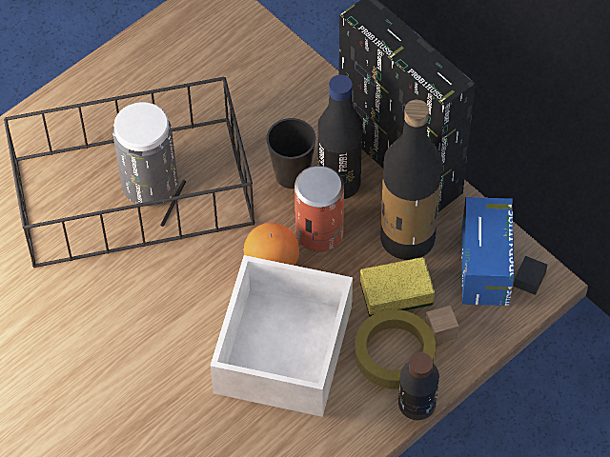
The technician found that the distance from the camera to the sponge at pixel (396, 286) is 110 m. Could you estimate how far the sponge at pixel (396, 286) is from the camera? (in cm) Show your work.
110 m can't be right, so I'll go by the picture.
Real size ≈ 9.2 cm
Endpoints: (363, 293), (430, 280)
Size in the image = √((430 - 363)² + (293 - 280)²) = 68 px
Focal length ≈ 1870 px
Distance = focal length · real size / size in the image = 1870 · 9.2 / 68 = 253.0 cm
